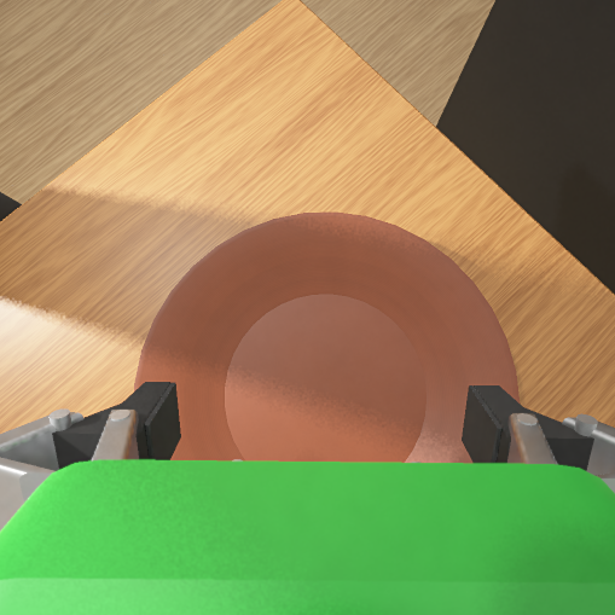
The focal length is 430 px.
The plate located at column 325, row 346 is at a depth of 23.3 cm.
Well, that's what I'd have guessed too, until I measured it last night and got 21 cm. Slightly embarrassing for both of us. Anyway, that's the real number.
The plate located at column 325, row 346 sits 21 cm from the camera.
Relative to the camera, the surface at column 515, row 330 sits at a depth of 21.2 cm.
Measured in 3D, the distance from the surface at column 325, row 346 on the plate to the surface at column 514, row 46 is 53.3 cm.
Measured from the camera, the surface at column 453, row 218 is 22.2 cm away.
